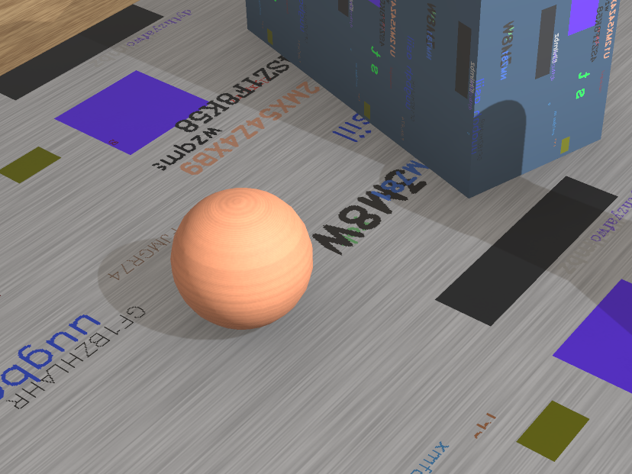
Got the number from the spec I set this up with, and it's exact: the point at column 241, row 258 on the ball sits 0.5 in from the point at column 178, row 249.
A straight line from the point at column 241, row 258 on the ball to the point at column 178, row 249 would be 0.5 in long.
